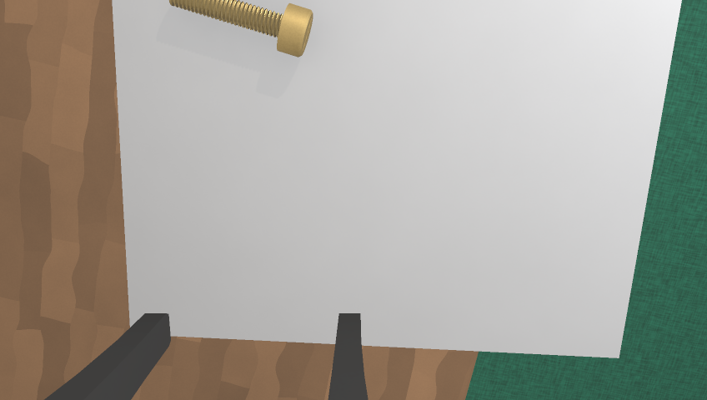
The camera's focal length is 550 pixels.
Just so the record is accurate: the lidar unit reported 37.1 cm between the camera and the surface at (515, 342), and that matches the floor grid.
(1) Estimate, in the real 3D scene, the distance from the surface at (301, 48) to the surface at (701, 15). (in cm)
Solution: 132.3 centimeters.
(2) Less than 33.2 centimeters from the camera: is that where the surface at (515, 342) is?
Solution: No.
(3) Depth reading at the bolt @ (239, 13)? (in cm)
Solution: 30.5 centimeters.
